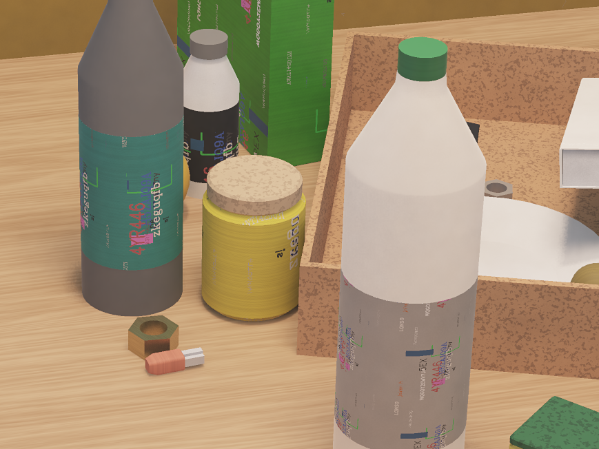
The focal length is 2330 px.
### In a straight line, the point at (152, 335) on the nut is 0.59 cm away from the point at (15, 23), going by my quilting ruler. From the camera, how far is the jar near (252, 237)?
1.68 m

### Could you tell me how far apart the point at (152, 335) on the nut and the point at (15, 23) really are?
I think there's been a mix-up: it looks like 0.59 m, not 0.59 cm.

